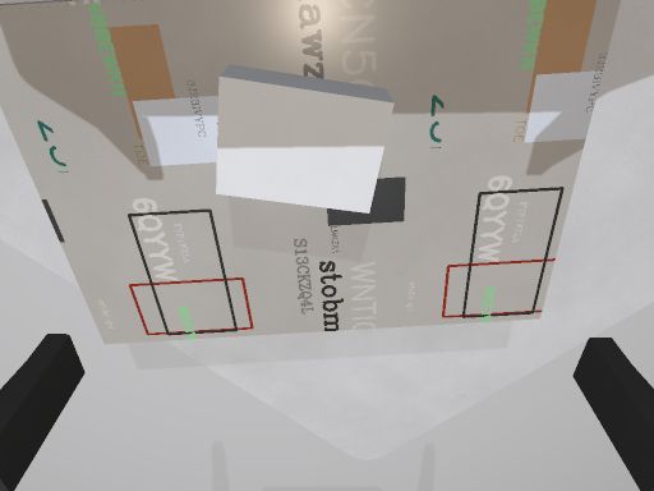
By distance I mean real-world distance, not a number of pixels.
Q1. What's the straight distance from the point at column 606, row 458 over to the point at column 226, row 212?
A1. 285 mm

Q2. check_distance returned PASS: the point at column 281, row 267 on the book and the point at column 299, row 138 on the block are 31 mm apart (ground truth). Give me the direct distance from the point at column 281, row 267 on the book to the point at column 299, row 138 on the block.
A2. 31 mm

